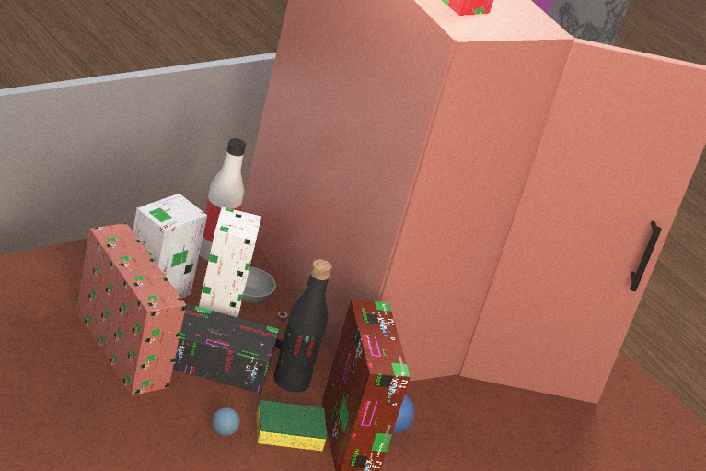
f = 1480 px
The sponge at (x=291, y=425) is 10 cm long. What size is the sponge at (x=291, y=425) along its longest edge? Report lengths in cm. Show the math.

Physical span: about 10.0 cm, as given
So the length is 10.0 cm.
